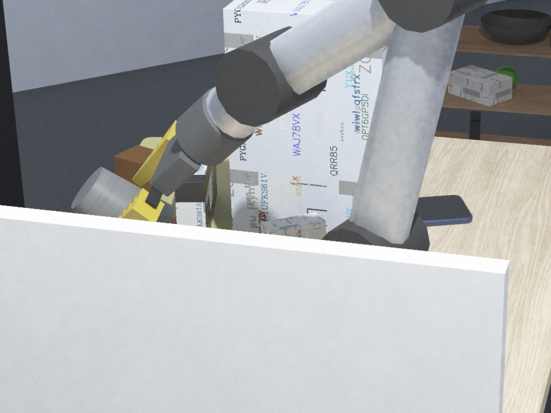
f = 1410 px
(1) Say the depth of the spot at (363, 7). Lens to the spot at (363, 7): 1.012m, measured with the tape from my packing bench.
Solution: 1.012m
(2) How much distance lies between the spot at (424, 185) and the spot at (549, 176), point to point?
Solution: 0.142m
